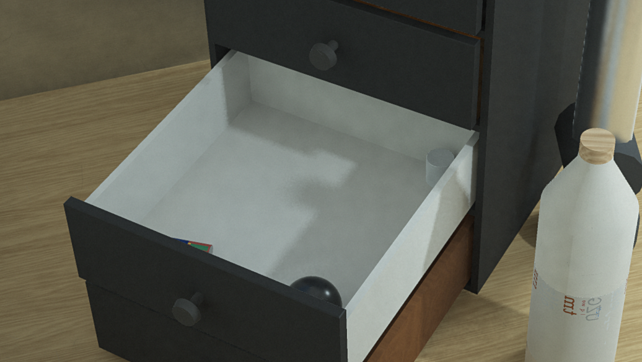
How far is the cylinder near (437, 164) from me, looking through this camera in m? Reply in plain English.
That's 1.5 meters.
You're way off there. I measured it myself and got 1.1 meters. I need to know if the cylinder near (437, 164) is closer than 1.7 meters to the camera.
Yes
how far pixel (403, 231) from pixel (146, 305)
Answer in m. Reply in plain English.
0.2 meters
